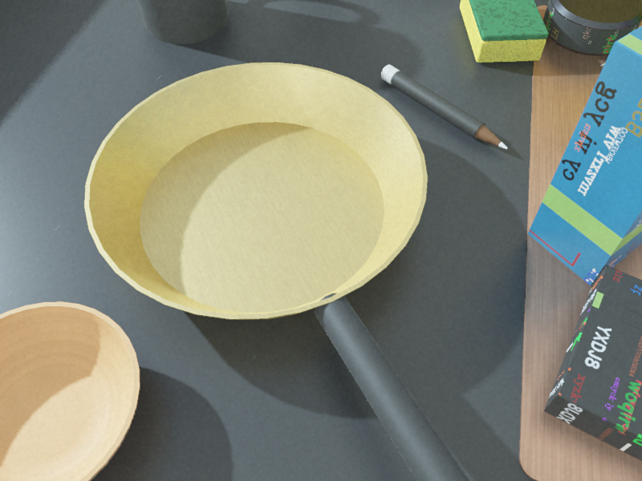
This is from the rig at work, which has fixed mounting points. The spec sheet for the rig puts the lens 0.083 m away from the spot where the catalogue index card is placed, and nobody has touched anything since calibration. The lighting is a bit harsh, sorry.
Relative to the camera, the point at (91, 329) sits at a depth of 0.375 m.
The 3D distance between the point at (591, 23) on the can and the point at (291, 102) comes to 0.282 m.
